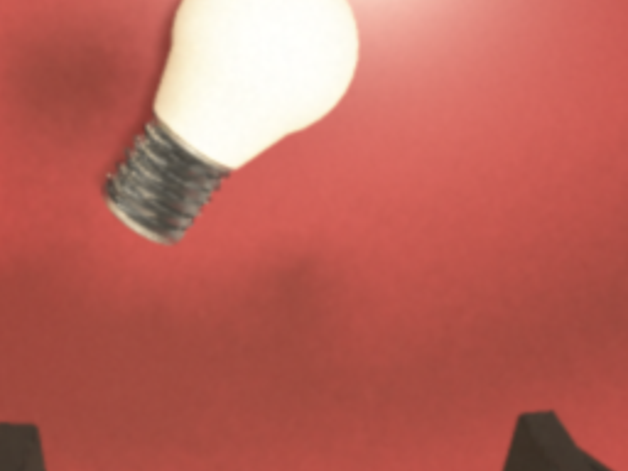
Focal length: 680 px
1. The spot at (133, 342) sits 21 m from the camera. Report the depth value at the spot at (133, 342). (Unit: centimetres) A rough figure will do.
That 21 m doesn't fit this picture. I'd estimate 21 cm.
